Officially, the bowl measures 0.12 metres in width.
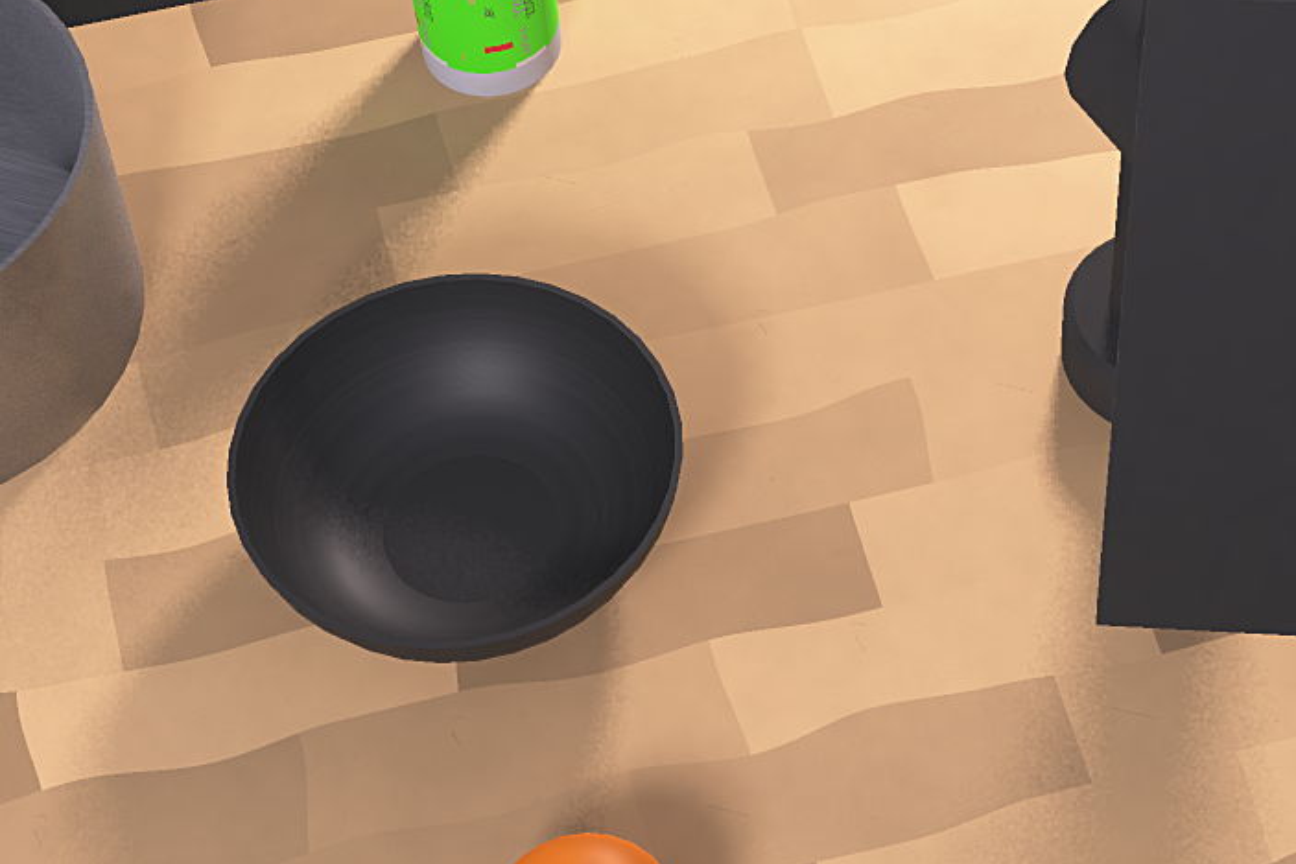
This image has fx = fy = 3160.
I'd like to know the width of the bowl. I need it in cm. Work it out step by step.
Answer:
True size ≈ 12.0 cm (given)
So the width is 12.0 cm.
